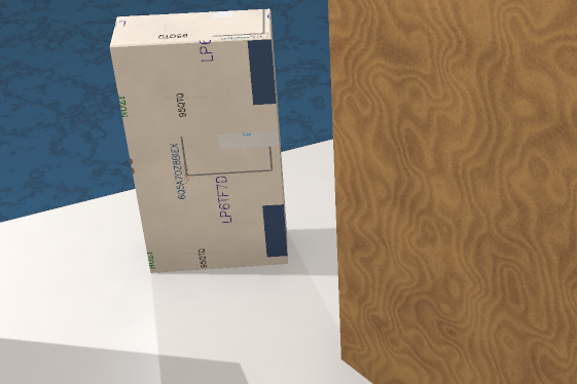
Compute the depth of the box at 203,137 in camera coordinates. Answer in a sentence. Along the camera's viewing axis, the box at 203,137 is 63 centimetres out.
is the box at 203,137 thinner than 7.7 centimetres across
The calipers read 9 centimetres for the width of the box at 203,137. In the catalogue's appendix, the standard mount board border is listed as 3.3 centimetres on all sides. Nope.
